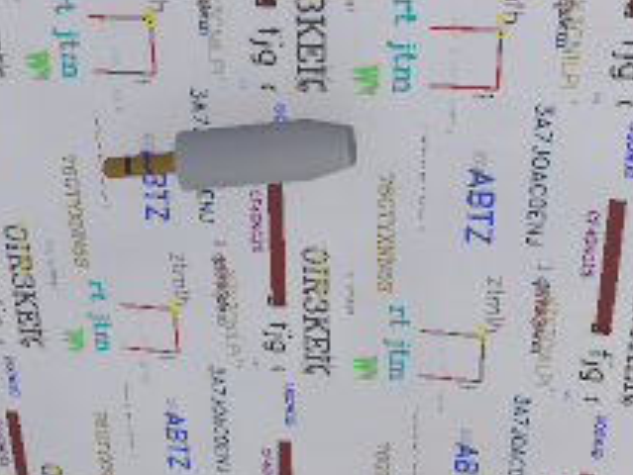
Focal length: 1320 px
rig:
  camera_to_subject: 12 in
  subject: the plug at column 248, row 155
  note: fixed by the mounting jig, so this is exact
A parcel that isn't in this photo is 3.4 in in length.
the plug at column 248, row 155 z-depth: 12 in
